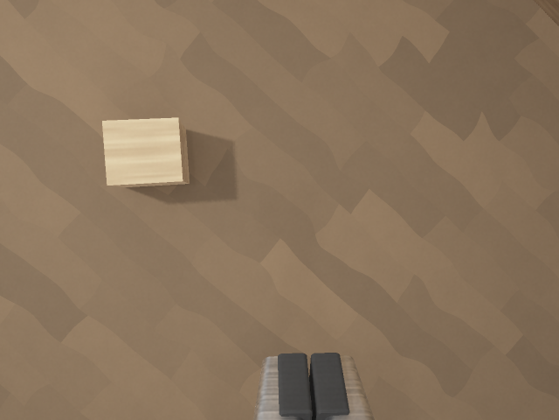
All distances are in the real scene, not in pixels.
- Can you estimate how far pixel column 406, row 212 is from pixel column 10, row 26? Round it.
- 36 centimetres
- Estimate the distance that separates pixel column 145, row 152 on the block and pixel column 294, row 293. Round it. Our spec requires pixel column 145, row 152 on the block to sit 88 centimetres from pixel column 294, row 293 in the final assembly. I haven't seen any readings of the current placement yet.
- 17 centimetres
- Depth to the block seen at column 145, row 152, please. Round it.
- 30 centimetres
